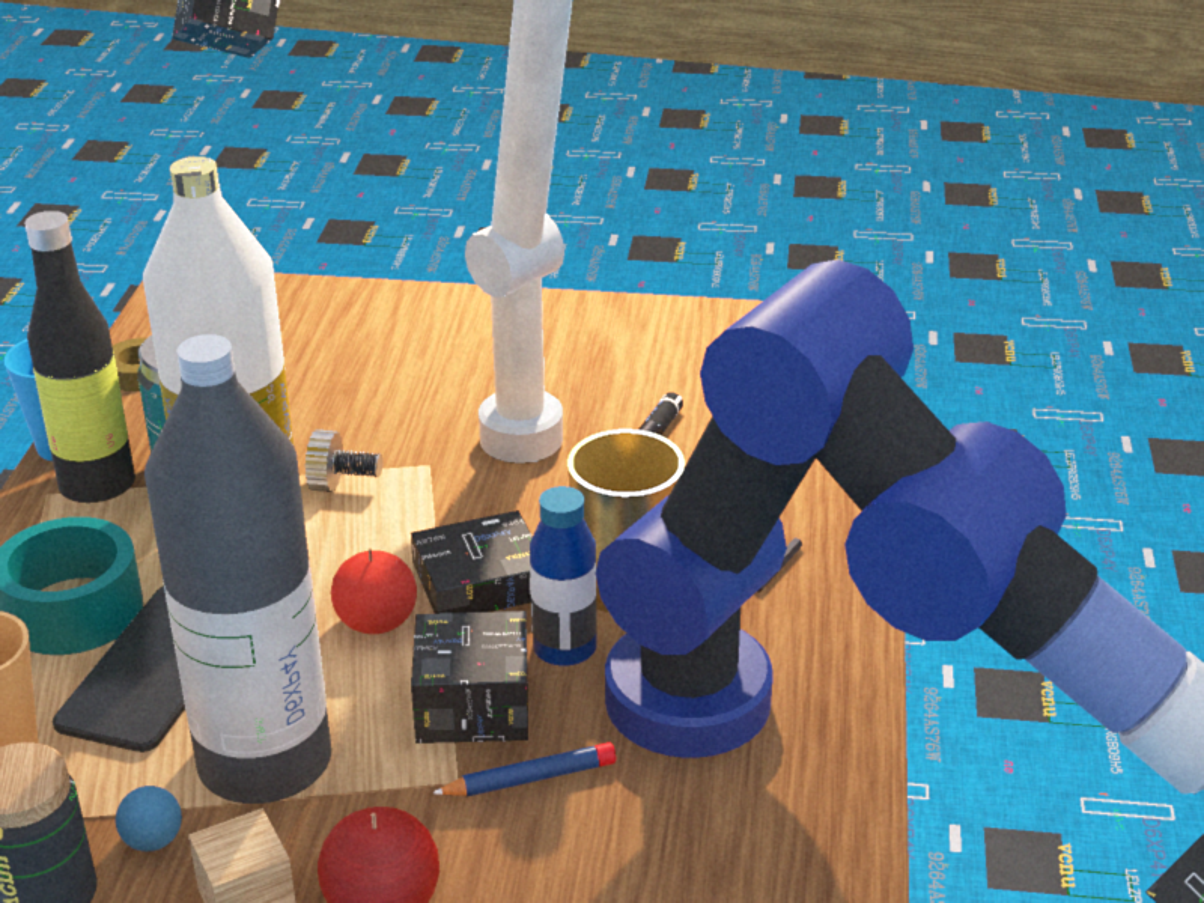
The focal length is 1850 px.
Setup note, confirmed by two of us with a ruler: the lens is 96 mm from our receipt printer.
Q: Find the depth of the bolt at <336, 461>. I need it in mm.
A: 1442 mm
